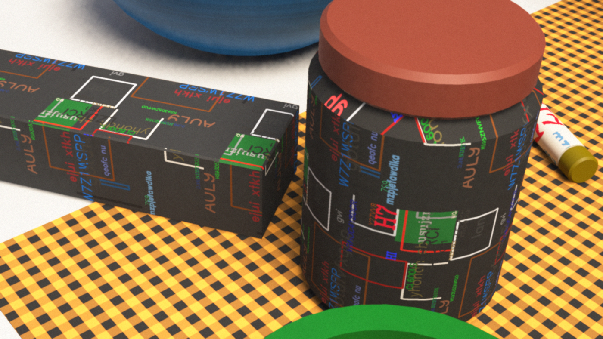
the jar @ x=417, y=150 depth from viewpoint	23.9 cm
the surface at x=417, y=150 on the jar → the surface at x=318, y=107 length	3.5 cm
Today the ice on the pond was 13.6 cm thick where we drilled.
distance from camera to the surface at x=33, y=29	46.9 cm
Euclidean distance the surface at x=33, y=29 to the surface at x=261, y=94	14.6 cm
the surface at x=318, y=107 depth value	25.5 cm
